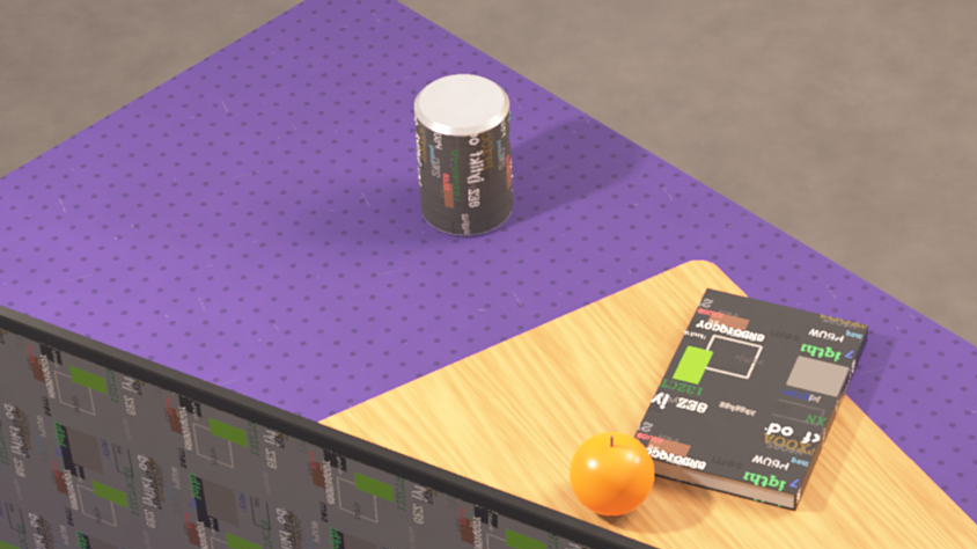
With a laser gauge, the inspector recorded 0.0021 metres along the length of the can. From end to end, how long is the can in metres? That 0.0021 metres doesn't fit this picture. I'd estimate 0.13 metres.
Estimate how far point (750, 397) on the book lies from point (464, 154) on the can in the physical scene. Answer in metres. ~0.3 metres.
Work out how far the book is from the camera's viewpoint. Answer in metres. ~2.03 metres.
